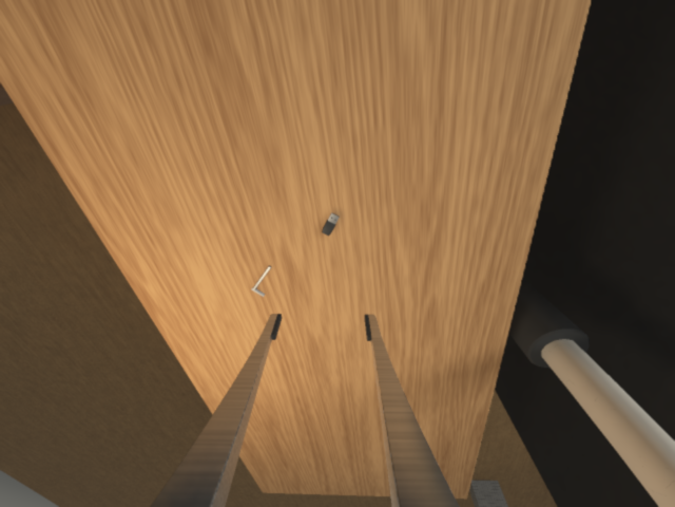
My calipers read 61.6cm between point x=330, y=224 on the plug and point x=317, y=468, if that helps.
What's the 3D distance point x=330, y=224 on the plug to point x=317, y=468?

From what you told me, 61.6cm.

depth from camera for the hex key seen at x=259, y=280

Depth: 32cm.

